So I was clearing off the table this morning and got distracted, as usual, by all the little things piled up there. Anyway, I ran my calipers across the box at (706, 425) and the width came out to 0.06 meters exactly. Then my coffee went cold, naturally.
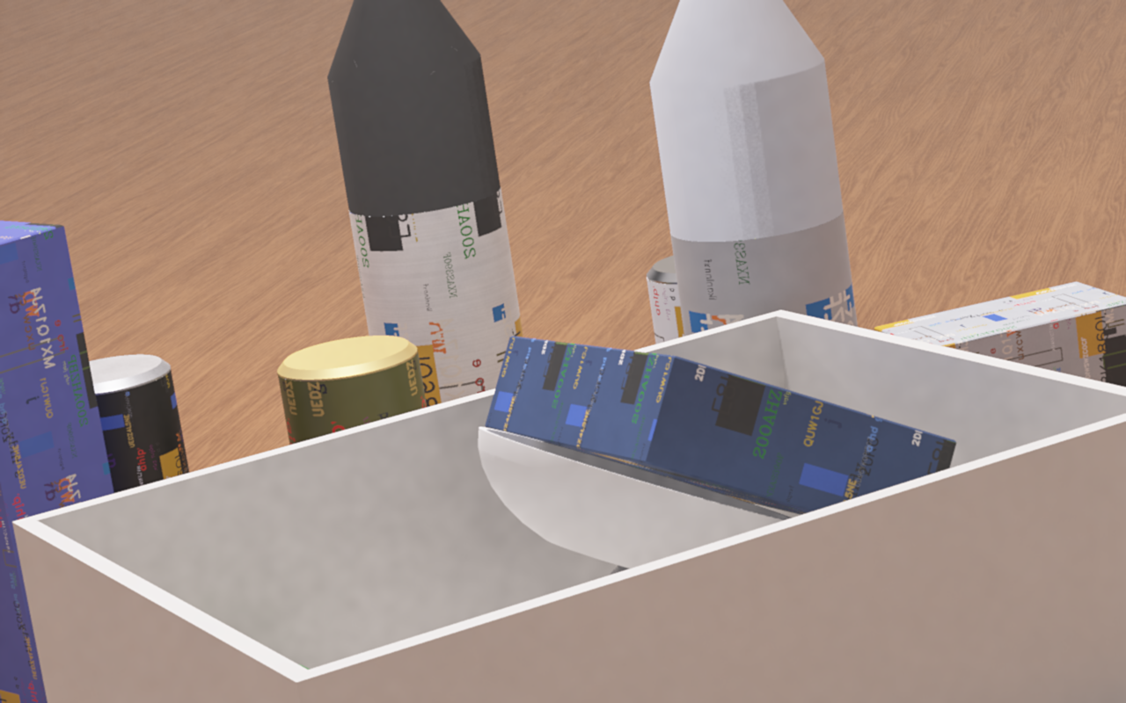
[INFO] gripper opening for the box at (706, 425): 0.06 meters
